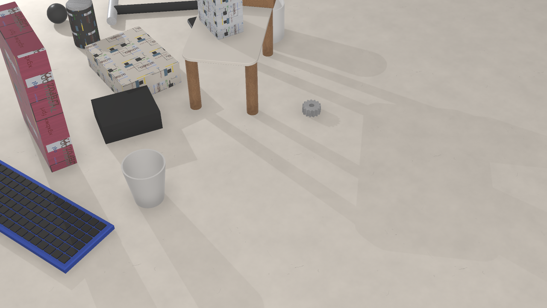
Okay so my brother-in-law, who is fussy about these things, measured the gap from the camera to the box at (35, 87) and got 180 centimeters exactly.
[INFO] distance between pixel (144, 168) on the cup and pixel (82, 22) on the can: 74 centimeters
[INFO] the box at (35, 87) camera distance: 180 centimeters
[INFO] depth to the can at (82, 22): 237 centimeters
